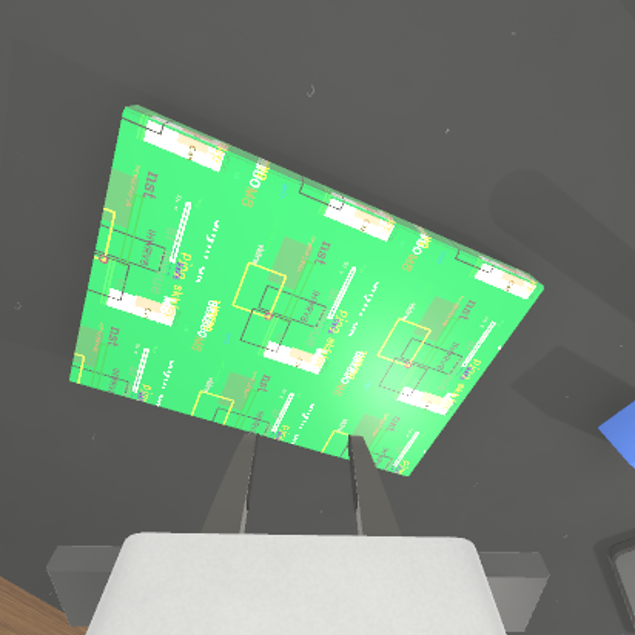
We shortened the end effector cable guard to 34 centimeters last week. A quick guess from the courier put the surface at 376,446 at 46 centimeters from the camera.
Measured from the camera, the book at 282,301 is 21 centimeters away.
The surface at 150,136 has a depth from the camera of 17 centimeters.
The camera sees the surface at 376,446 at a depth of 25 centimeters.
